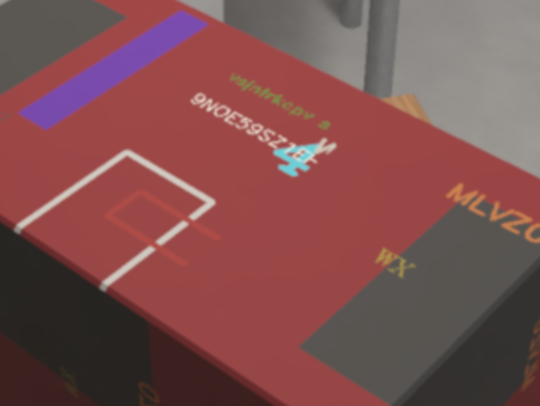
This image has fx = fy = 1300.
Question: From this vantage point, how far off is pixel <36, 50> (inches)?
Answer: About 10.4 inches.

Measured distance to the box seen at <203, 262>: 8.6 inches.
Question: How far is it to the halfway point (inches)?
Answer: Going by the figure you gave, it's 4.3 inches.

